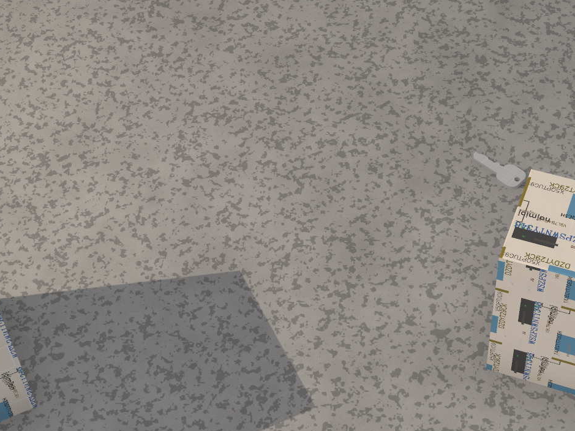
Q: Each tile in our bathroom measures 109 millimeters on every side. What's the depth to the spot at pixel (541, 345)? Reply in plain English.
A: Roughly 822 millimeters.
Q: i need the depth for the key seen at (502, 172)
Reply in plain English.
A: I'd say 965 millimeters.
